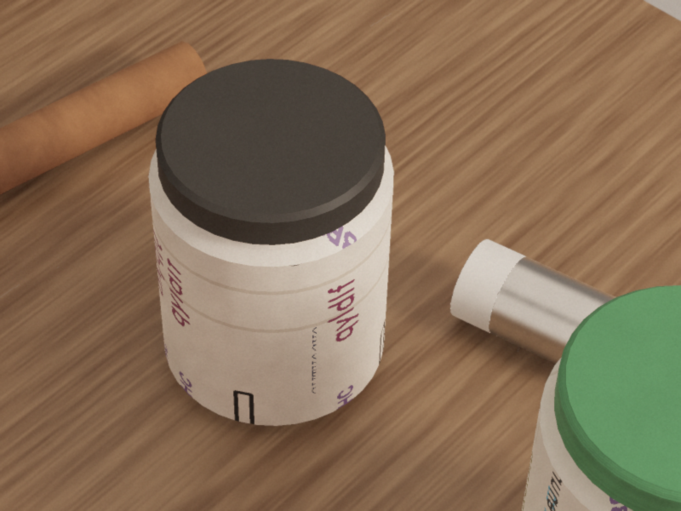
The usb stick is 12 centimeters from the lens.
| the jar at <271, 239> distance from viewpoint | 58 centimeters |
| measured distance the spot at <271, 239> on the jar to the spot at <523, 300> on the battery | 13 centimeters |
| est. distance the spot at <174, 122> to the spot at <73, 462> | 14 centimeters |
